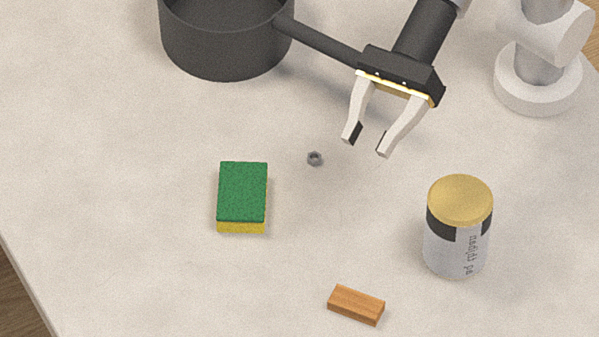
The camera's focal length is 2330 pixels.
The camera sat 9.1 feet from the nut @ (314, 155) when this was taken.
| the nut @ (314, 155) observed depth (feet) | 9.1 |
